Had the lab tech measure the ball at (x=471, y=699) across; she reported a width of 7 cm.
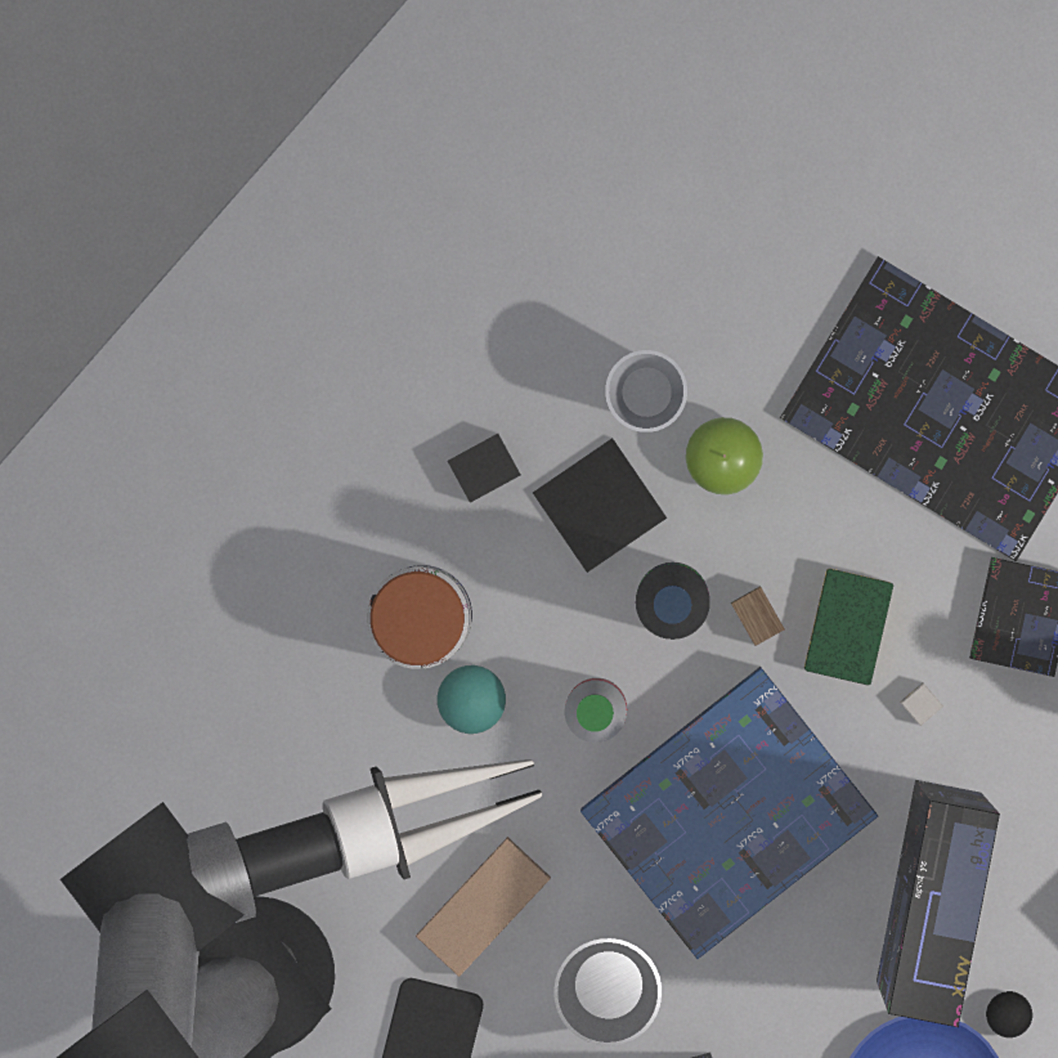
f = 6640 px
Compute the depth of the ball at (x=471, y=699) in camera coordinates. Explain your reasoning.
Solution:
True size ≈ 7.0 cm (as stated)
Endpoints: (438, 699), (505, 699)
Size in pixels = 505 - 438 = 67 px
Depth = focal length · true size / size in pixels = 6640 · 7.0 / 67 = 693.7 cm
